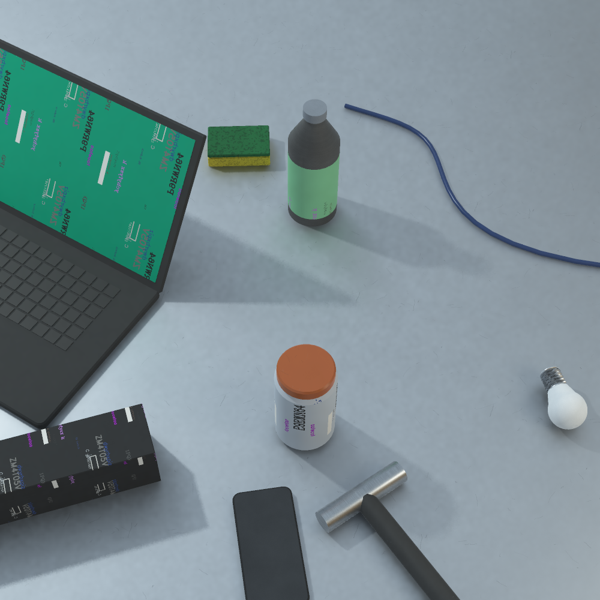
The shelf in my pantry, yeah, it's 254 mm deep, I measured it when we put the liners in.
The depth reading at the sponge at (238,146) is 1523 mm.
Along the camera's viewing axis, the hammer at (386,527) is 1187 mm out.
